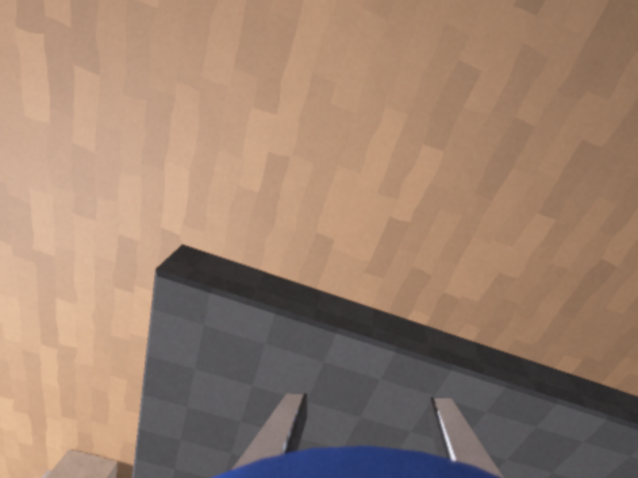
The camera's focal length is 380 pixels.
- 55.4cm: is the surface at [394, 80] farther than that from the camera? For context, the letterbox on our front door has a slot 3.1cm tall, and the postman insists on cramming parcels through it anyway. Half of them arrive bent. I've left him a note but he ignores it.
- yes
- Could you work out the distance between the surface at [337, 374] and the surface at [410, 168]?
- Estimated: 71.1cm.
